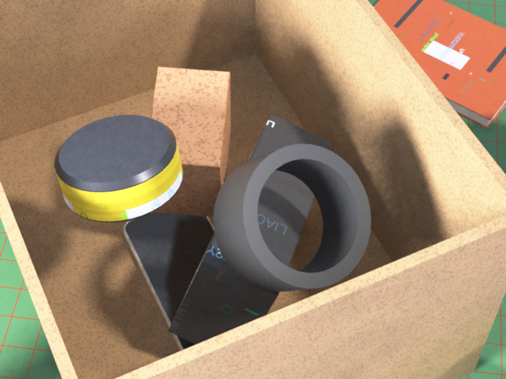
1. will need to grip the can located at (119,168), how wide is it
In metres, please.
0.08 metres.
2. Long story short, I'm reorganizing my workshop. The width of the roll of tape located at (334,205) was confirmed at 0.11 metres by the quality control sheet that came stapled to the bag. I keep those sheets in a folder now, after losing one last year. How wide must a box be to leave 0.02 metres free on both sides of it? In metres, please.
0.15 metres.
